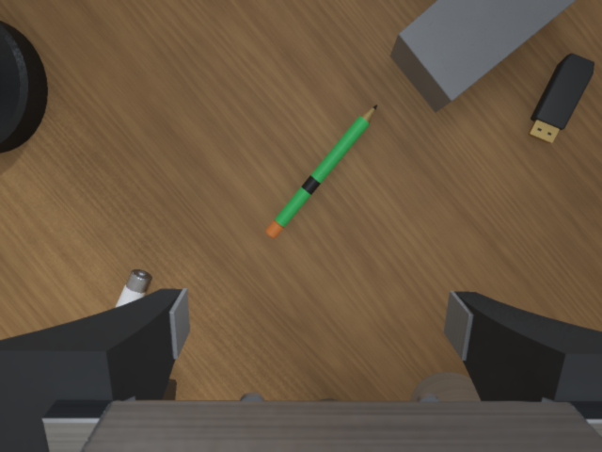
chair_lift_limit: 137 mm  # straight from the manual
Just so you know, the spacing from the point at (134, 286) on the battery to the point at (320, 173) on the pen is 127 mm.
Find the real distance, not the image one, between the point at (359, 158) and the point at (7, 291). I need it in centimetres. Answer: 23.9 centimeters
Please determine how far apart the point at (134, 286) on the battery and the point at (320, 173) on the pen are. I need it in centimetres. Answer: 12.7 centimeters
